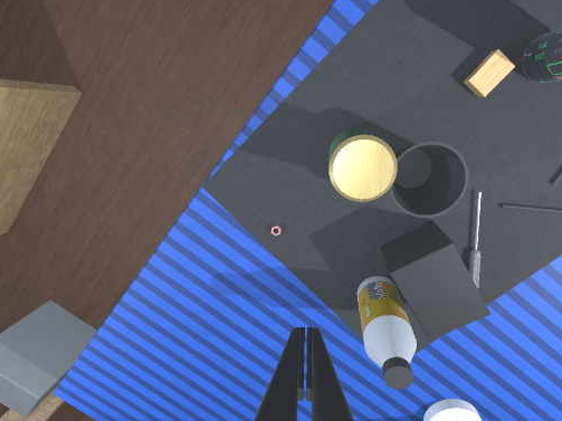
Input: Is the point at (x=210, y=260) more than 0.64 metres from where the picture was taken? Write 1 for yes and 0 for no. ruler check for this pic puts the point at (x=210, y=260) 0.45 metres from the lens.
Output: 0
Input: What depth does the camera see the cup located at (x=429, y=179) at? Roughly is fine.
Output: 0.37 metres
